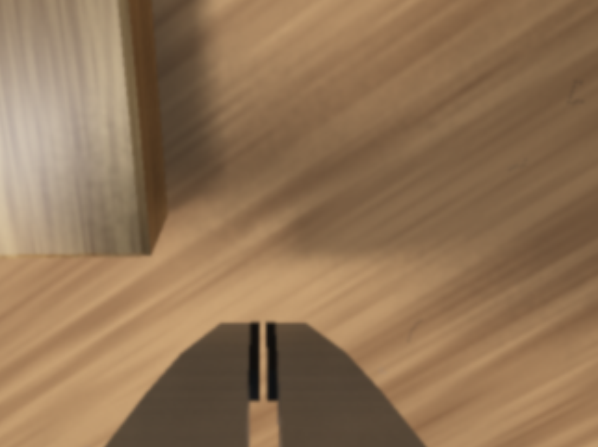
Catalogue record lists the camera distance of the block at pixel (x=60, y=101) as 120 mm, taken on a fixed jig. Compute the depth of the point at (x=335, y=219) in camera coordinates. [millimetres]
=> 164 mm
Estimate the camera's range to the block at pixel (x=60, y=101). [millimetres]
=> 120 mm
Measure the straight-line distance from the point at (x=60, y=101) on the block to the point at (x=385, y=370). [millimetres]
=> 117 mm
